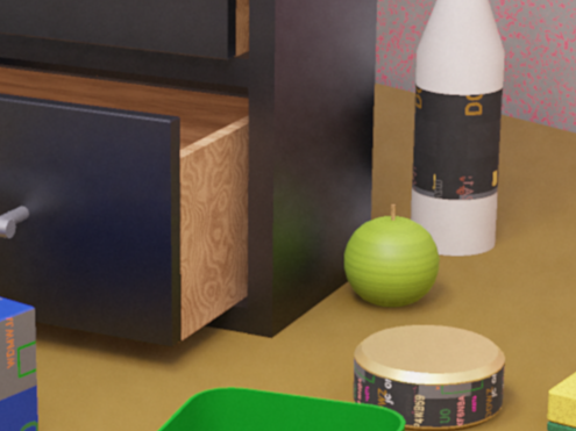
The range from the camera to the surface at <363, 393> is 44.7 inches.
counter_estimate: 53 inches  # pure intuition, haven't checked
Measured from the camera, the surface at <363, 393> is 44.7 inches away.
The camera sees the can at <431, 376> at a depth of 43.7 inches.
